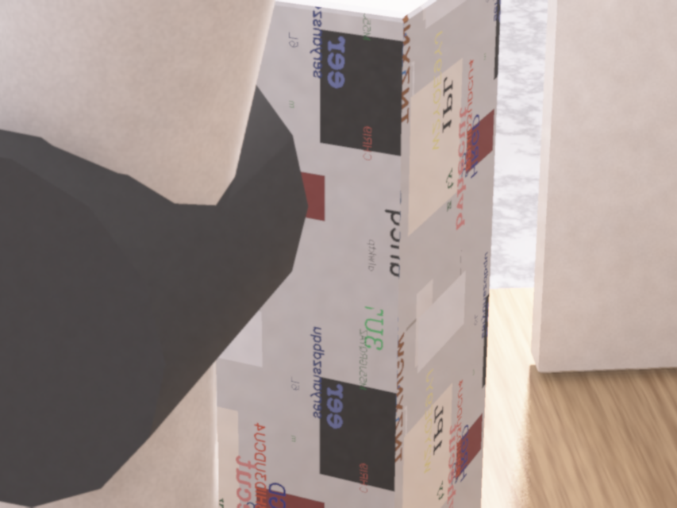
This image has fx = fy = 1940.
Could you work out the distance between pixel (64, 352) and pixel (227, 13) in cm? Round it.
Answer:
6 centimetres
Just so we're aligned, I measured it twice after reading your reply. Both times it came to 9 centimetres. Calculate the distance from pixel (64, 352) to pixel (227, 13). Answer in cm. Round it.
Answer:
9 centimetres
